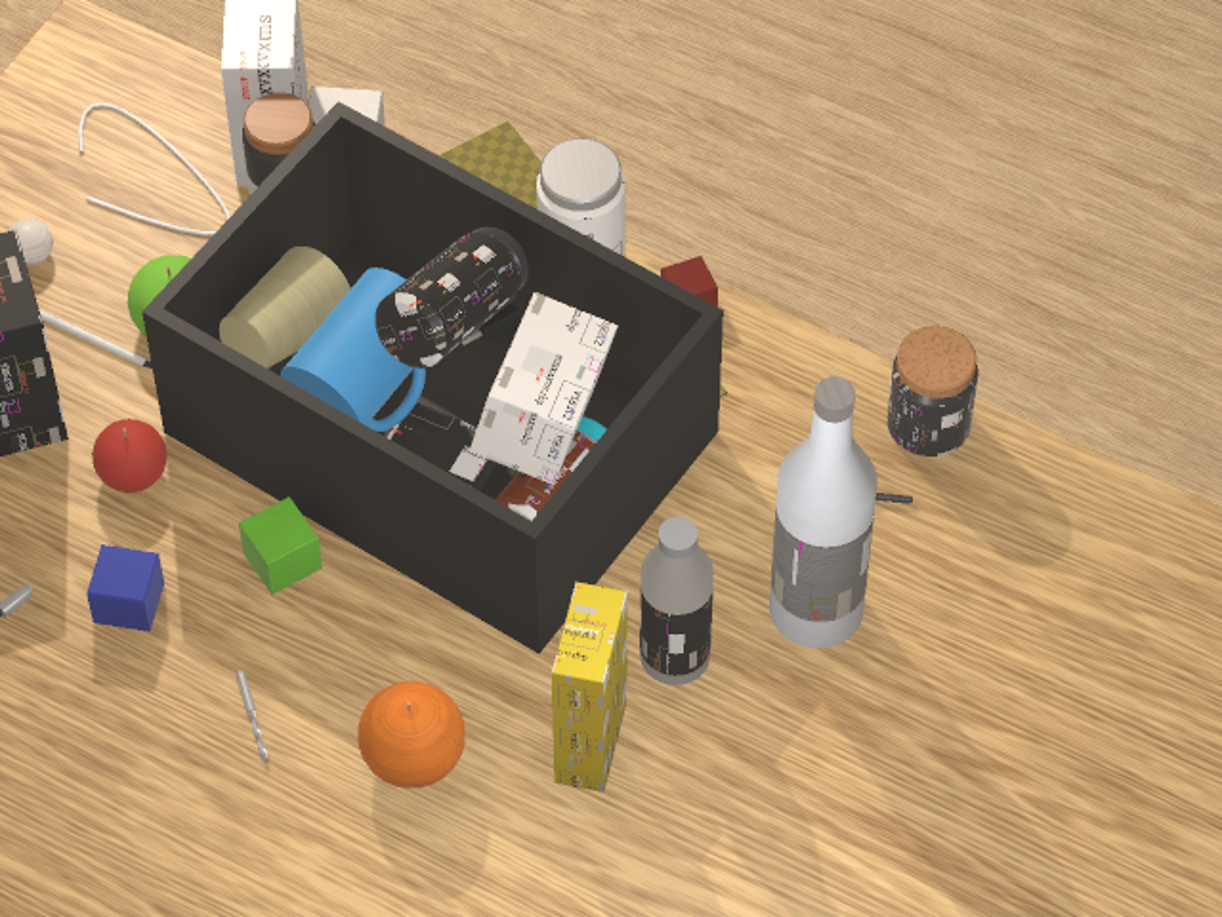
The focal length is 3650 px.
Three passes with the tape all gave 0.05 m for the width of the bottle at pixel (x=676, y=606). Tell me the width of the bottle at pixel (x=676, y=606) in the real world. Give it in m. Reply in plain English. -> The true width of the bottle at pixel (x=676, y=606) is 0.05 m.
